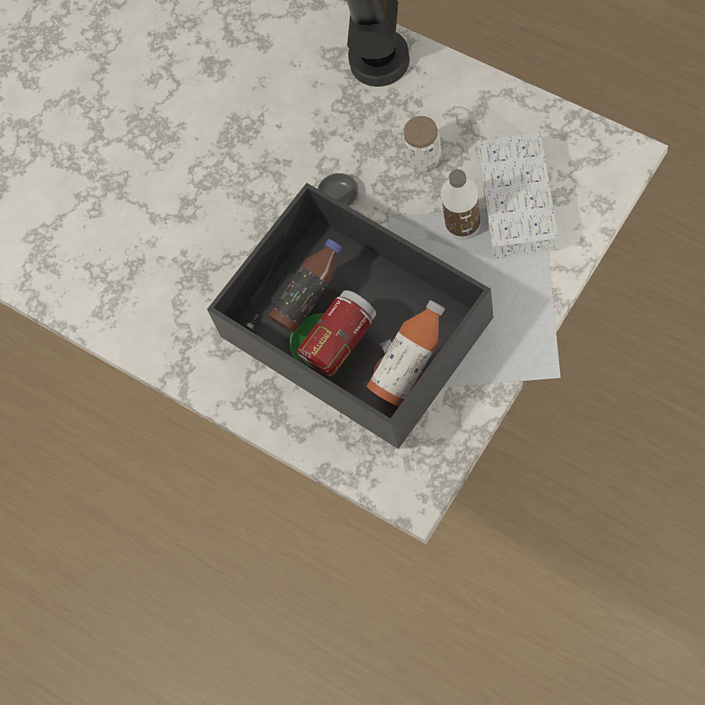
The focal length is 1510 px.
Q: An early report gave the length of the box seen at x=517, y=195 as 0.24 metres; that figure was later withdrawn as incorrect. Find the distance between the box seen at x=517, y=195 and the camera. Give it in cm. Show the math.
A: Physical span ≈ 23.1 cm
Opposite edges: (509, 136), (526, 254)
Span in pixels = √((526 − 509)² + (254 − 136)²) = 119 px
Depth = focal length × physical span / span in pixels = 1510 × 23.1 / 119 = 293.1 cm
